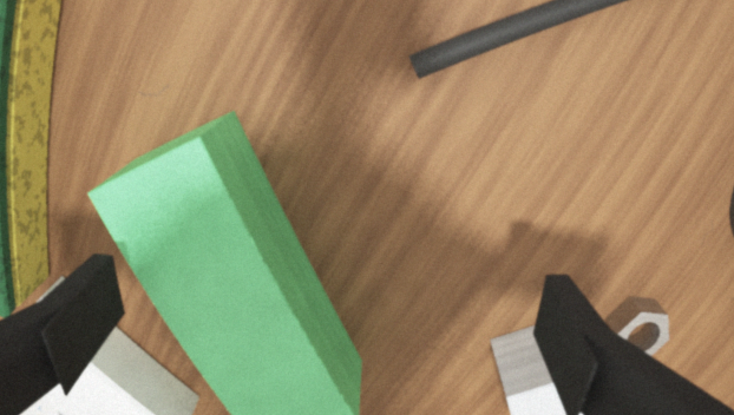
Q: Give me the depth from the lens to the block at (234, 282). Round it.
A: Around 12 centimeters.
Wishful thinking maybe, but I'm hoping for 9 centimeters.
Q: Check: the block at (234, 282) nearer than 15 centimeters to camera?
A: yes
